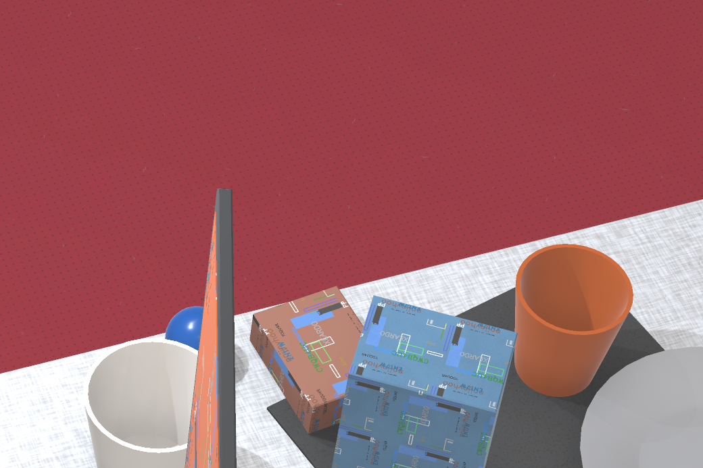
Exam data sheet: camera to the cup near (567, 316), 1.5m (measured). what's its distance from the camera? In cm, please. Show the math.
Distance from the camera = 150.0 cm (given)
So the depth is 150.0 cm.
